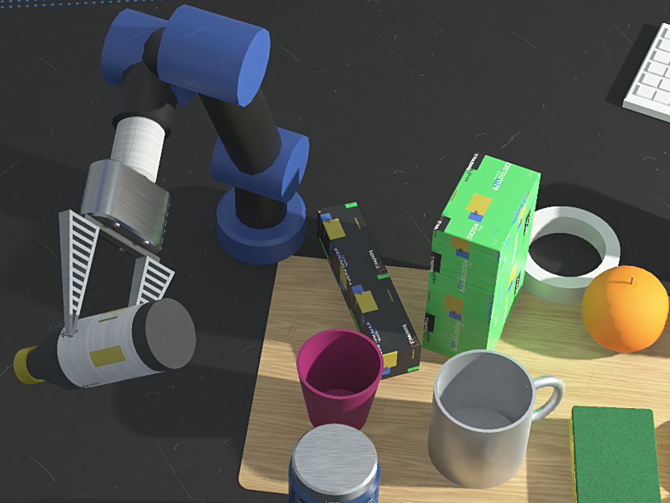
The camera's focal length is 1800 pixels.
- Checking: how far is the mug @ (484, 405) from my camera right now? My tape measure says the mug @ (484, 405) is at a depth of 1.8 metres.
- 1.8 metres
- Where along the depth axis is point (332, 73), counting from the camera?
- about 2.11 metres
